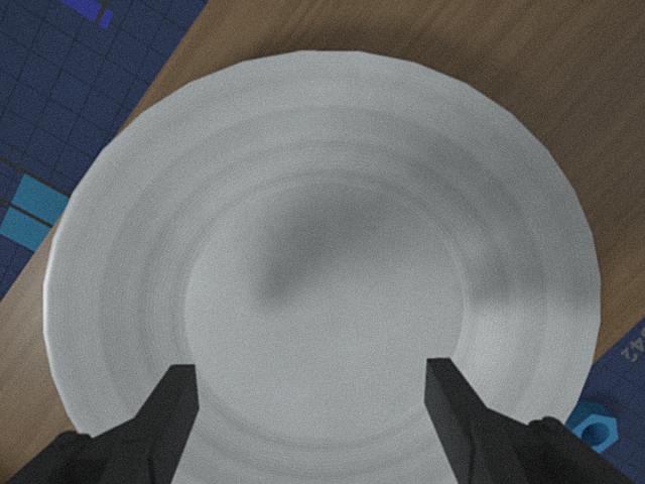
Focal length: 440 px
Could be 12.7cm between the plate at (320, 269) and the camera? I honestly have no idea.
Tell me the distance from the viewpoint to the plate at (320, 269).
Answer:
17.1cm.
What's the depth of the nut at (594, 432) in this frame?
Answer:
19.9cm.
